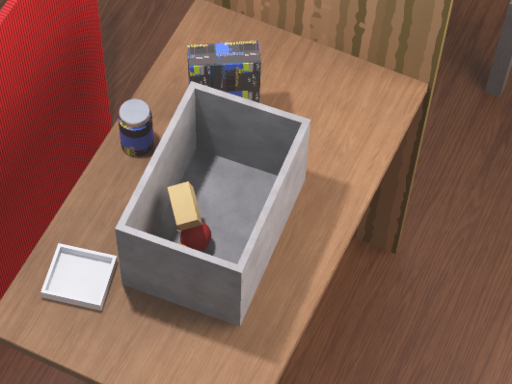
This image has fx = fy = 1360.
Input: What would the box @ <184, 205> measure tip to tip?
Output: 0.09 metres
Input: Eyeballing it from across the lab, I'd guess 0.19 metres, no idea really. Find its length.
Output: 0.09 metres
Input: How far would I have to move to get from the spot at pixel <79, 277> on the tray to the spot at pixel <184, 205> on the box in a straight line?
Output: 0.27 metres
